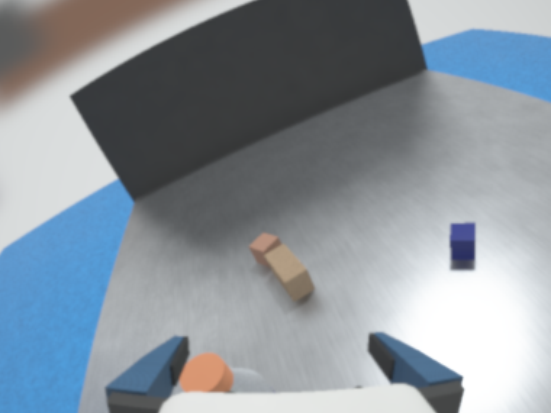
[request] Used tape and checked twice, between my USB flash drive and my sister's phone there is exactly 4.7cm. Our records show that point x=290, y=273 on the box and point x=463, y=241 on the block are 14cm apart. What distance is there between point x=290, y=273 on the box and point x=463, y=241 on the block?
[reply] 14cm
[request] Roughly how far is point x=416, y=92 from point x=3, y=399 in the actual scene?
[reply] 201.5cm
